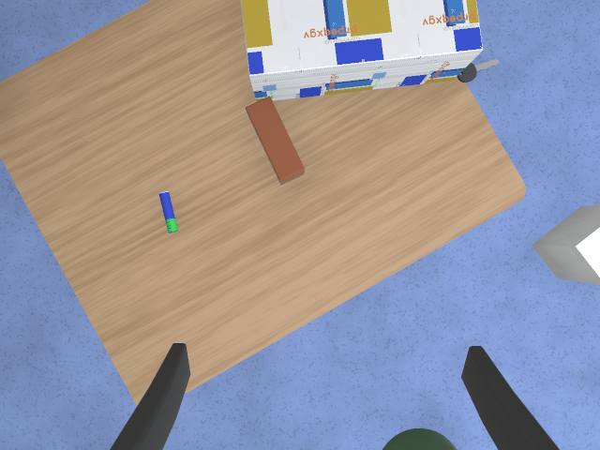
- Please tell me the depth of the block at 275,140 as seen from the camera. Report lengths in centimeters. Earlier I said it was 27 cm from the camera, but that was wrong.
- 39.6 cm
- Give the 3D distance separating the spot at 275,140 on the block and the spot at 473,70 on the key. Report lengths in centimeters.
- 23.5 cm
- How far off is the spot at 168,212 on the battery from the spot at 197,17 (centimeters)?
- 21.8 cm
